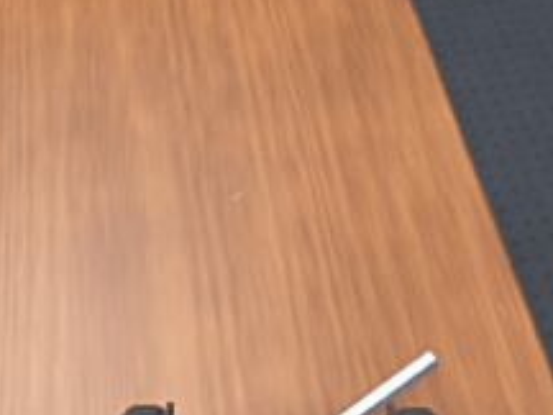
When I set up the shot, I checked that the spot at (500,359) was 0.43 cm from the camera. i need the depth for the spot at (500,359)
Roughly 22.4 cm. The 0.43 cm figure must have the wrong number or unit.

